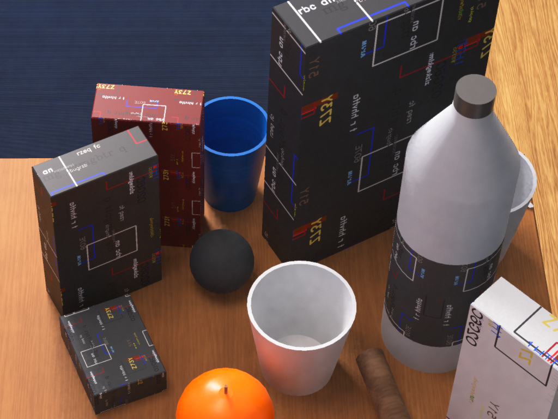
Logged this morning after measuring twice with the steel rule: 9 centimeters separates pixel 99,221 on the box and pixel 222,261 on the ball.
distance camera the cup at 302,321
The camera is separated from the cup at 302,321 by 109 centimeters.
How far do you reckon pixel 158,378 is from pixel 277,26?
Measured in 3D, the distance from pixel 158,378 to pixel 277,26 is 23 centimeters.
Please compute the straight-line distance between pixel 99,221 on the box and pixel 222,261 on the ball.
From pixel 99,221 on the box to pixel 222,261 on the ball it is 9 centimeters.
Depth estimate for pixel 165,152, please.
Pixel 165,152 has a depth from the camera of 106 centimeters.
